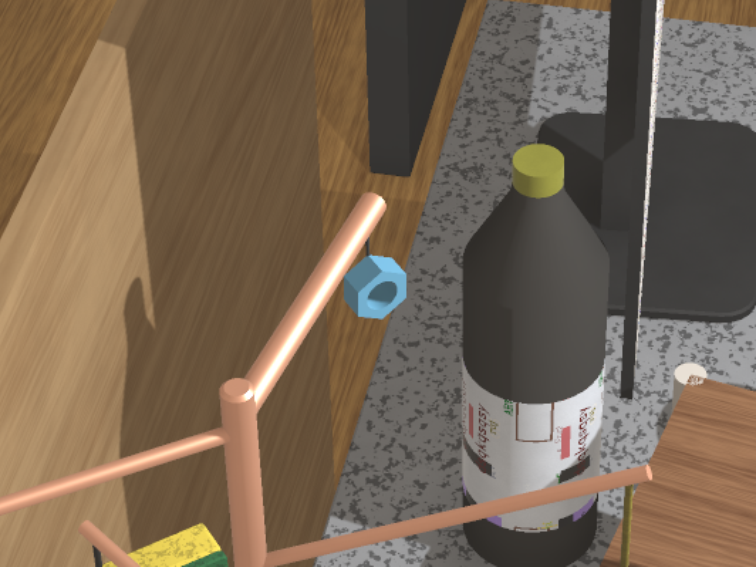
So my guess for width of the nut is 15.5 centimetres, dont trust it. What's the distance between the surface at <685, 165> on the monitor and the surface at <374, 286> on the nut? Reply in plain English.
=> A string stretched from the surface at <685, 165> on the monitor to the surface at <374, 286> on the nut would measure 81.4 centimetres.
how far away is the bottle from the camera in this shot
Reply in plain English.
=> Along the camera's viewing axis, the bottle is 155.3 centimetres out.
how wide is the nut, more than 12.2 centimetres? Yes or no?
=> No
